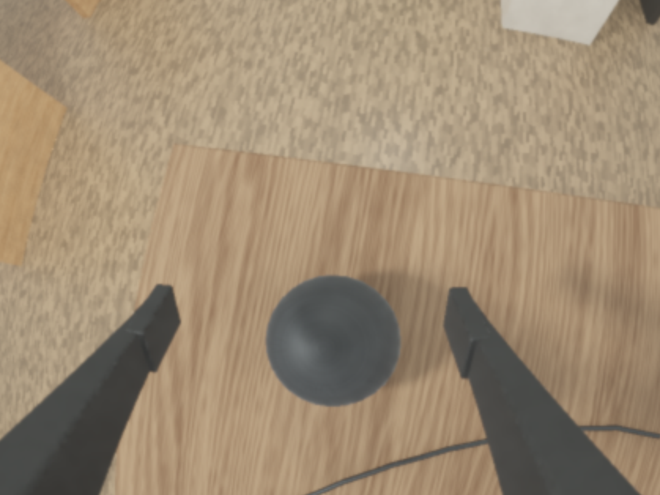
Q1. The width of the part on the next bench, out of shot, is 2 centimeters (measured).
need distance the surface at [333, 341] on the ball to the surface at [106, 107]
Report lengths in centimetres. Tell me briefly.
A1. The distance is about 153.4 centimeters.

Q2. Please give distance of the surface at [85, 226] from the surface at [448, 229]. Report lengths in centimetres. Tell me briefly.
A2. My estimate is 138.5 centimeters.

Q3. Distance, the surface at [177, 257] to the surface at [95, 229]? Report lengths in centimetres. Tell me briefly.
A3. That's roughly 122.4 centimeters.

